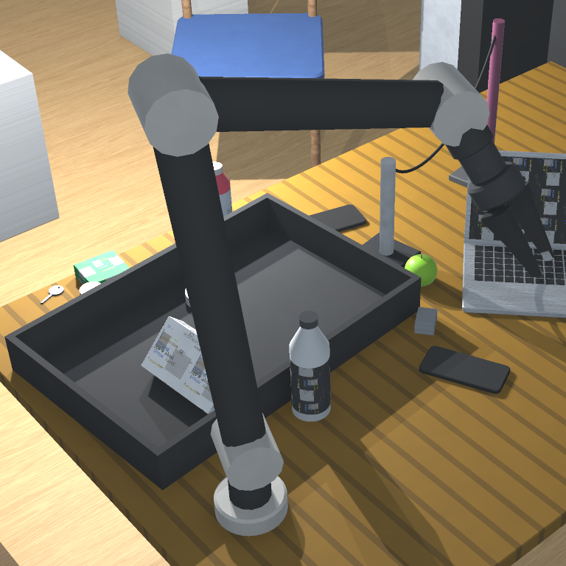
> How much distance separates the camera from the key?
Roughly 2.15 meters.
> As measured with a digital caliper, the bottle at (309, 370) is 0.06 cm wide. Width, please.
About 0.06 meters, going by the photo. Is 0.06 cm a typo?
